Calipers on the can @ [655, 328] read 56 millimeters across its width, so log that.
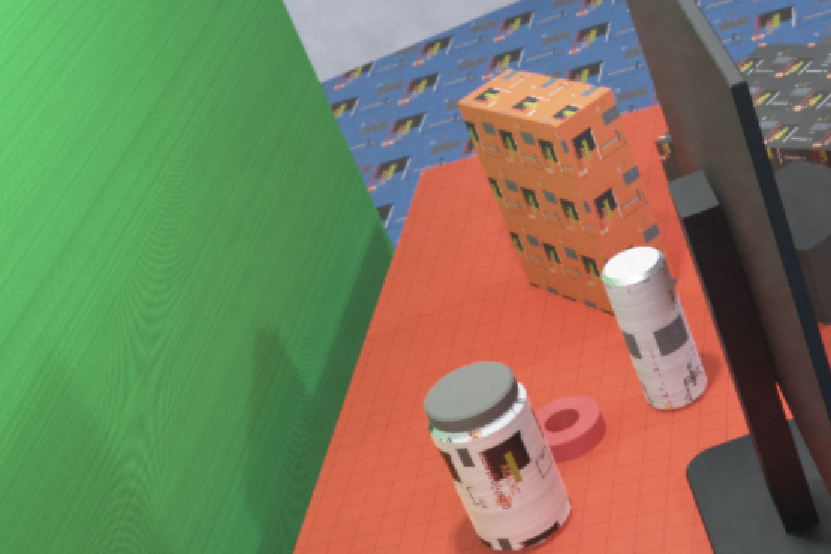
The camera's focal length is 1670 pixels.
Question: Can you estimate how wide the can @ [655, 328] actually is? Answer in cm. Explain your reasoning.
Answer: Real size: about 5.6 cm (given)
There's nothing to calculate: the width is 5.6 cm.
